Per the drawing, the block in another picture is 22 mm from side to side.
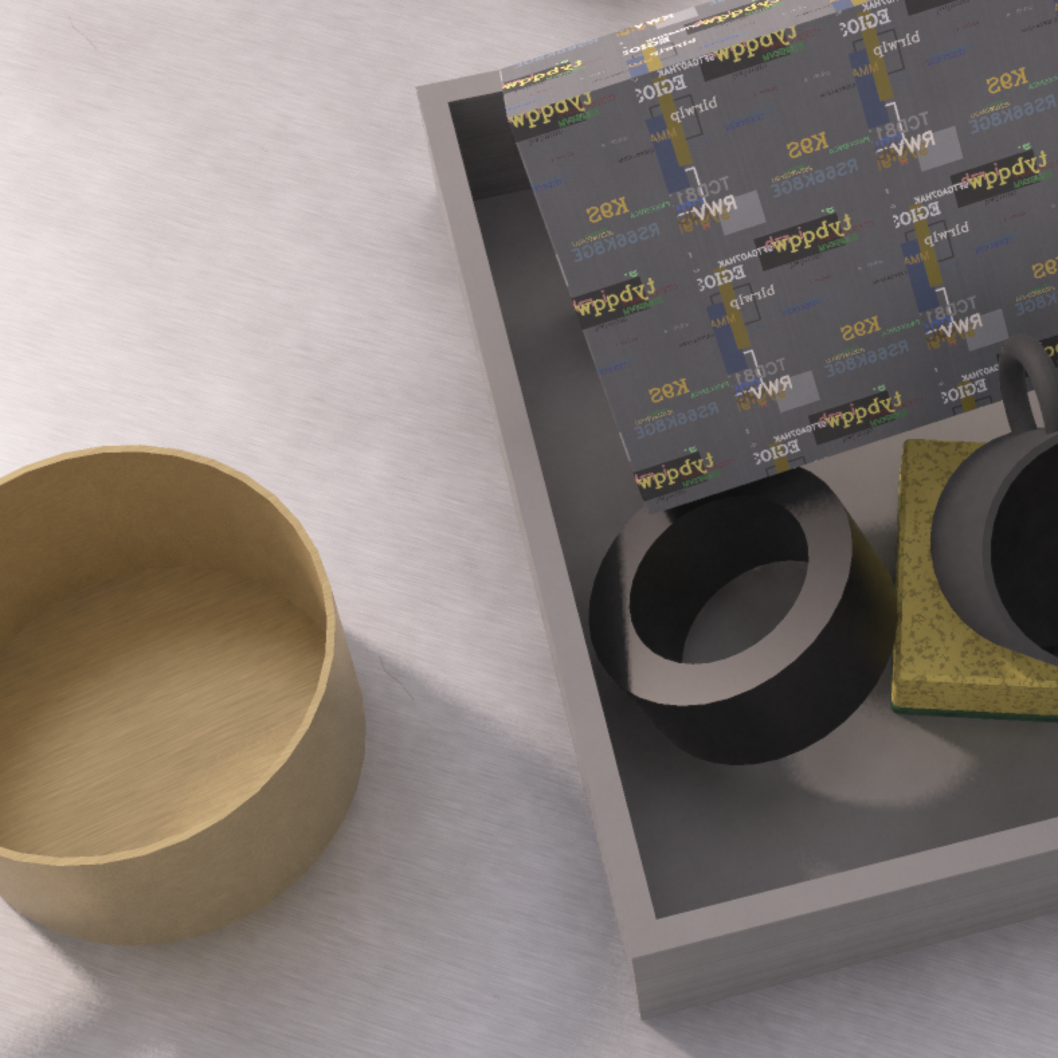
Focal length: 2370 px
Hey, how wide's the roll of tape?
108 mm
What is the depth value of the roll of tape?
873 mm
